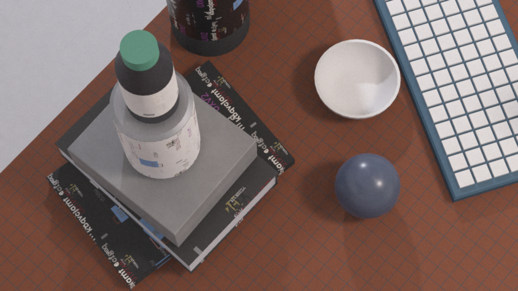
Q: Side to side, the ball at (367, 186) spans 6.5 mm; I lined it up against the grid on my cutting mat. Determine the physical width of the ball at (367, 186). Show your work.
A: 6.5 mm can't be right, so I'll go by the picture.
Distance from the camera ≈ 108.2 cm
Edge pixels: (338, 200), (396, 171)
Apparent size = √((396 − 338)² + (200 − 171)²) = 65 px
Focal length ≈ 1080 px
Real size = distance from the camera × apparent size / focal length = 108.2 × 65 / 1080 = 6.5 cm
